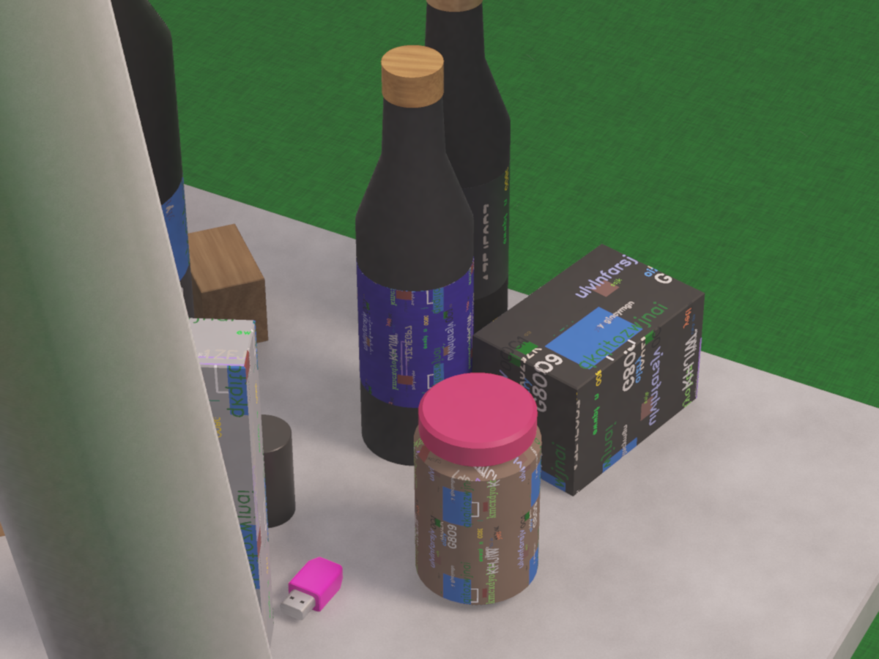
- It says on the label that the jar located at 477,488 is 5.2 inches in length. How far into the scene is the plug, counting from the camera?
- about 55.1 inches
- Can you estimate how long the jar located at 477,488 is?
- 5.2 inches
